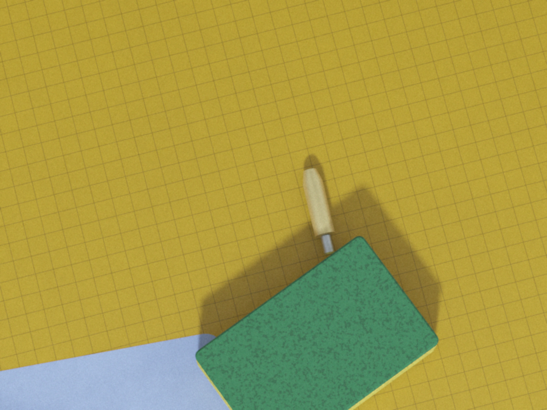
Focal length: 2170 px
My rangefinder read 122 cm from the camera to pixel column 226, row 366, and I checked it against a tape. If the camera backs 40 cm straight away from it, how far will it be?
162 cm
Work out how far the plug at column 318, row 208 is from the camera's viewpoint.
Around 126 cm
